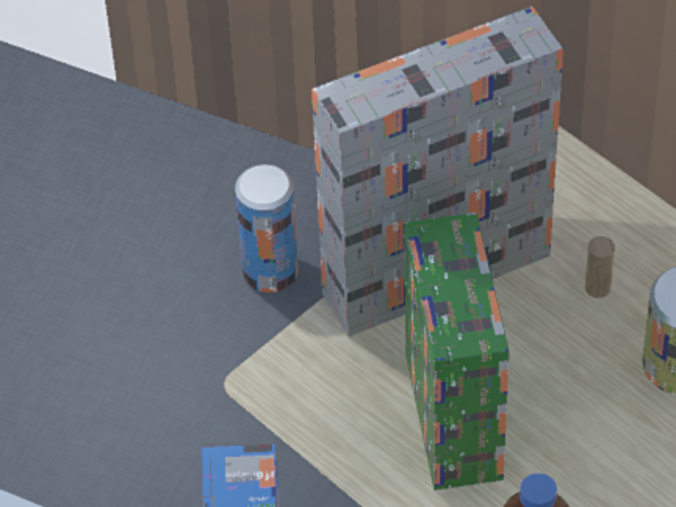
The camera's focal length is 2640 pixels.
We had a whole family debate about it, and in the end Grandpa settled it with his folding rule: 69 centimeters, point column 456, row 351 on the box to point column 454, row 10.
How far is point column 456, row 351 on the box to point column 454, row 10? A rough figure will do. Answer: 69 centimeters
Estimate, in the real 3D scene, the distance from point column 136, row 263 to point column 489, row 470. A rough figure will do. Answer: About 42 centimeters
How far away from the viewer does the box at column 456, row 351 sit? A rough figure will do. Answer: About 221 centimeters
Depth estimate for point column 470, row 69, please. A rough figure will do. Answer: About 227 centimeters
